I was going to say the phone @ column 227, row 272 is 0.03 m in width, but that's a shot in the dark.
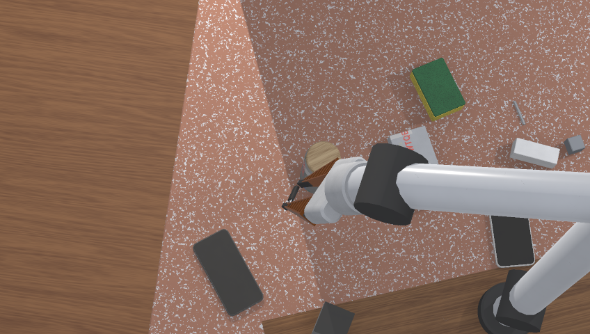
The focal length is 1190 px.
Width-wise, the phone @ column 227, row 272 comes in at 0.07 m.
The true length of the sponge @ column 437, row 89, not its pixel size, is 0.1 m.
